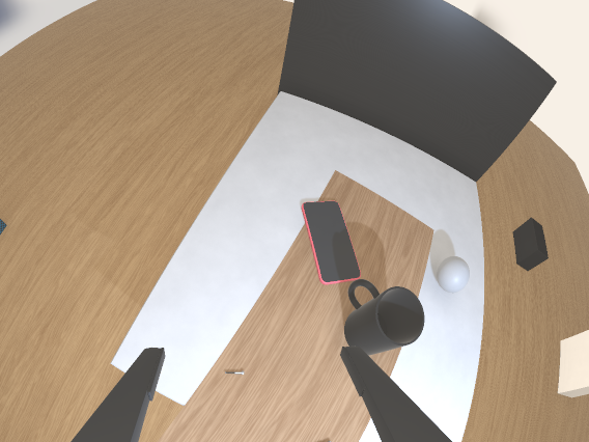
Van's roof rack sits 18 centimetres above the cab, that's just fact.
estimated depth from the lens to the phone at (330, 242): 48.4 centimetres
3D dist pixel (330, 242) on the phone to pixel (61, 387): 121 centimetres
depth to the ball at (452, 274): 45.5 centimetres
